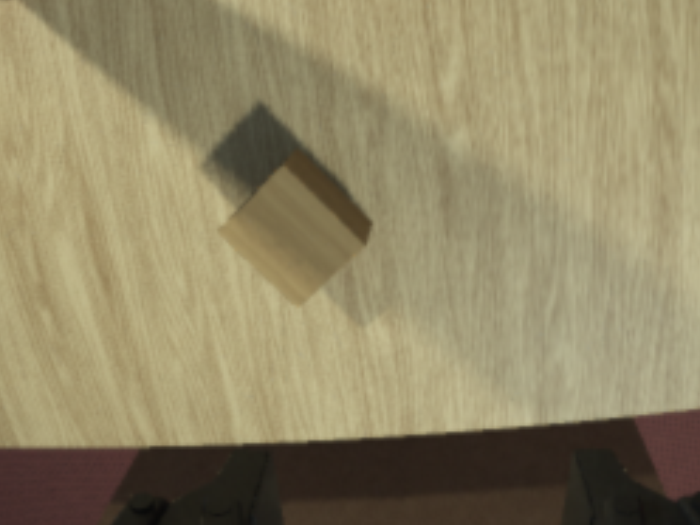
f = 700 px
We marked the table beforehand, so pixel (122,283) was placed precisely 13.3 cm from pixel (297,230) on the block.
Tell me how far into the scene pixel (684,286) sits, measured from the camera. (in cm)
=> Approximately 36.9 cm
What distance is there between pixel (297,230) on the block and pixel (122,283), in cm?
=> 13.3 cm
